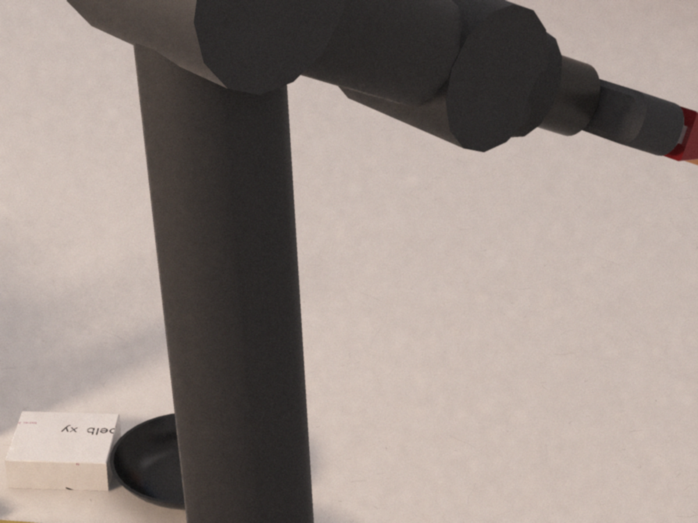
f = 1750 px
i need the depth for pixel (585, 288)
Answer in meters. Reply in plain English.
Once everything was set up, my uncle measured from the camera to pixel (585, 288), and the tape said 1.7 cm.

Roughly 1.69 meters. The 1.7 cm figure must have the wrong number or unit.

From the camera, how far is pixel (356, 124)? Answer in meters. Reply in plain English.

Somewhere near 2.01 meters.

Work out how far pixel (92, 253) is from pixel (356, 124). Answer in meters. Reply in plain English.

0.41 meters

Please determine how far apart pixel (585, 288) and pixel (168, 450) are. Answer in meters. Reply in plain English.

Looks like 0.47 meters.

